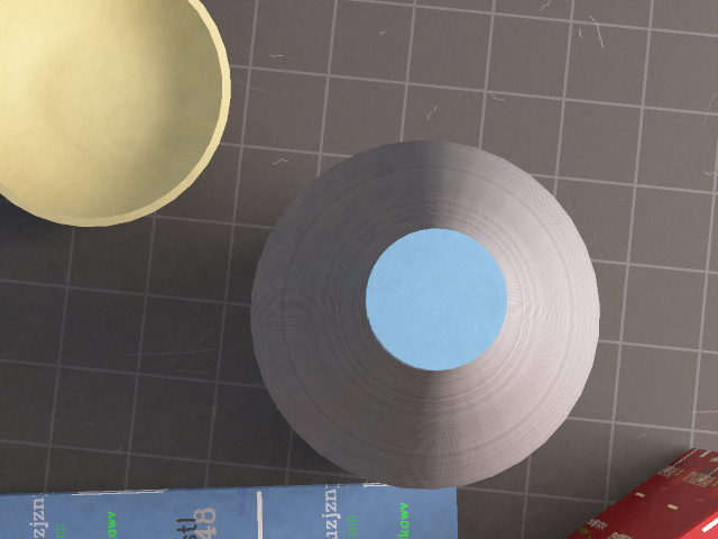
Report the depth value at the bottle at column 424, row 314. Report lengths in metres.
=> 0.413 m, roughly.
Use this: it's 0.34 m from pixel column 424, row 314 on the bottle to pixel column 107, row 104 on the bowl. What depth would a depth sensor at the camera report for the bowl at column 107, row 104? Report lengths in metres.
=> Depth: 0.731 m.
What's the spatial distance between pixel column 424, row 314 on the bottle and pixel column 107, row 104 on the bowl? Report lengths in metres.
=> Using the given value, 0.34 m.
